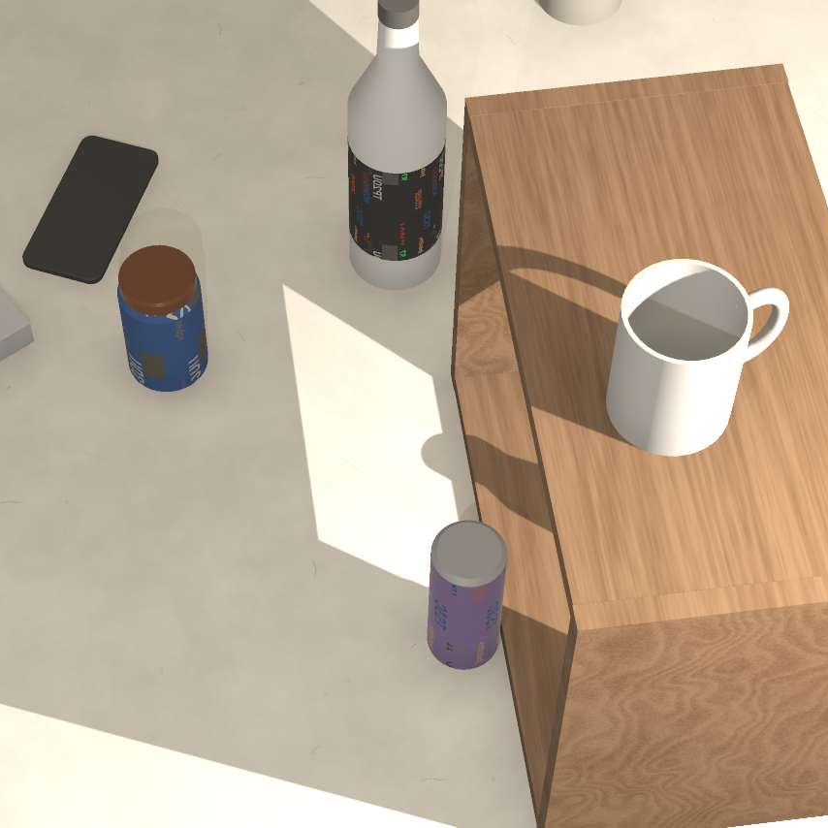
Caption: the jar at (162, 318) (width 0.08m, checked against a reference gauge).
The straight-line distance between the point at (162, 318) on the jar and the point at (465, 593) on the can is 0.43m.
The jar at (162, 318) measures 0.08m across.
